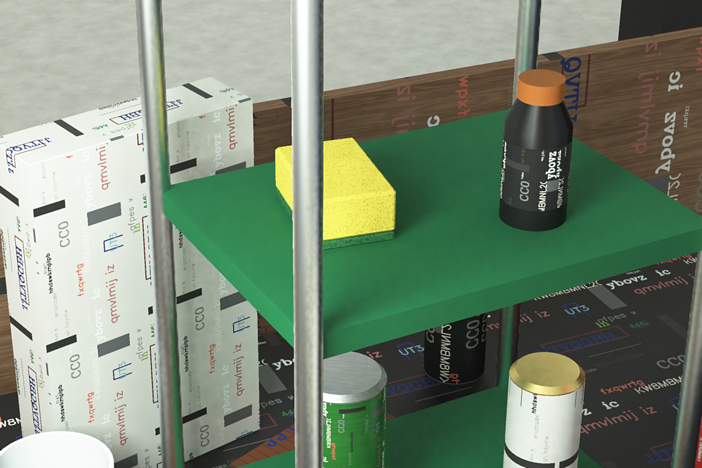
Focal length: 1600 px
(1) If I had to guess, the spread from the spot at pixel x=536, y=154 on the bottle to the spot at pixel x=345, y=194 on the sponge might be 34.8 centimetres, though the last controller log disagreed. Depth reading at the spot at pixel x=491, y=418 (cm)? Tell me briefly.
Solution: Estimated at 130.1 centimetres.
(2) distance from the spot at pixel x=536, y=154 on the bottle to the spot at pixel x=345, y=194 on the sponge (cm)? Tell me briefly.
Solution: That's roughly 12.5 centimetres.
